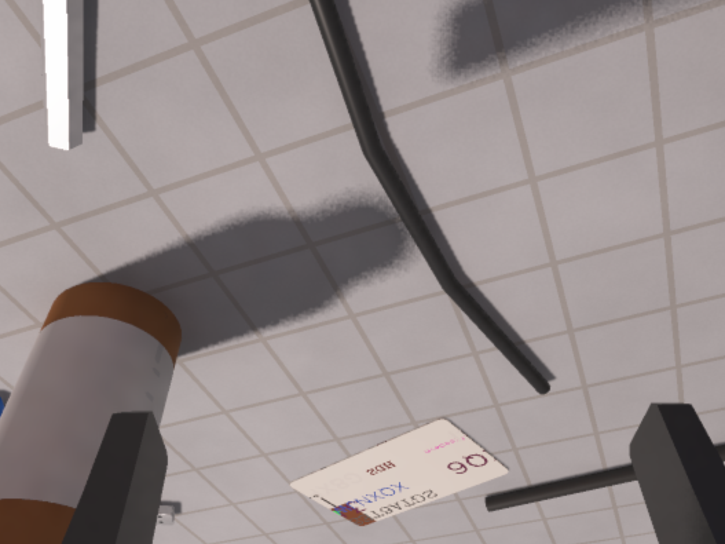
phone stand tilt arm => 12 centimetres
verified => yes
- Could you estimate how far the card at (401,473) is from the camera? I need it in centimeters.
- 29.9 centimetres
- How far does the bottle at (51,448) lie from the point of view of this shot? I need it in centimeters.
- 17.5 centimetres
